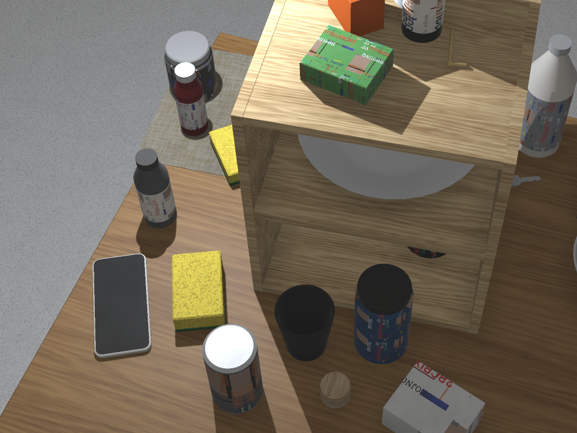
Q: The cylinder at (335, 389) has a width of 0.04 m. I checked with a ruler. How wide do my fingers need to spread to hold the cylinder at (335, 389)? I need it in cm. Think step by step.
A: True size ≈ 4.0 cm (as stated)
There's nothing to calculate: the width is 4.0 cm.
